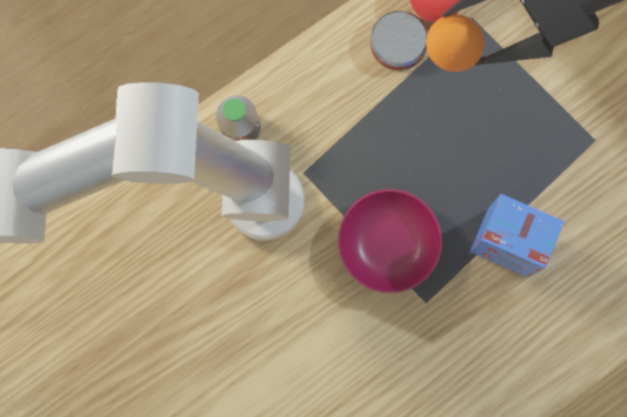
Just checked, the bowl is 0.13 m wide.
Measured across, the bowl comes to 0.13 m.
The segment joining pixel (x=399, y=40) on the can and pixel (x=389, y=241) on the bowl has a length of 0.26 m.
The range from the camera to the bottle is 1.52 m.
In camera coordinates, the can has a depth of 1.64 m.
